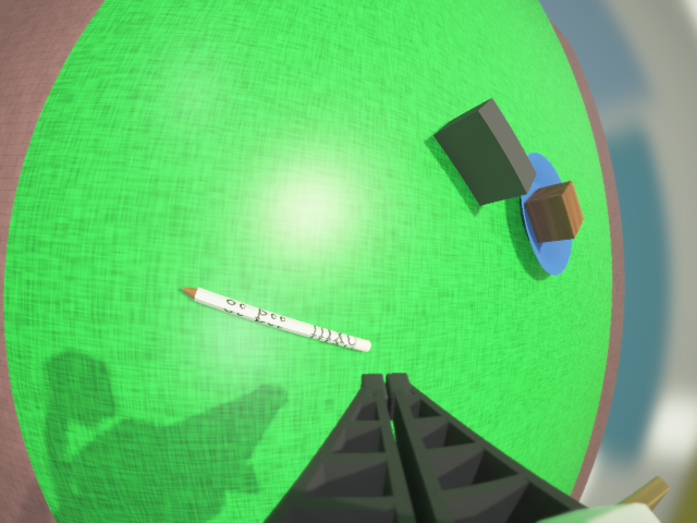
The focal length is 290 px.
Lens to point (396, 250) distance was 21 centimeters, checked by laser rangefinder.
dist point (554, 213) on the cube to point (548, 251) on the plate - 7 centimeters
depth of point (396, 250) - 21 centimeters
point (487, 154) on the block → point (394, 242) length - 11 centimeters
